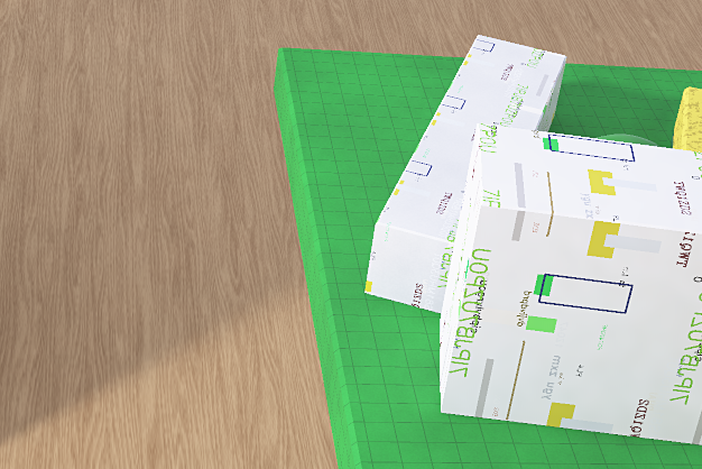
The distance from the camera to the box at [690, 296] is 61.3 cm.
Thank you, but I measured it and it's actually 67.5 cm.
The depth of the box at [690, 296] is 67.5 cm.
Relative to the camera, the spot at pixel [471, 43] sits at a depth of 284.5 cm.
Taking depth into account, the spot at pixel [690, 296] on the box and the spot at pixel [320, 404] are 131.5 cm apart.
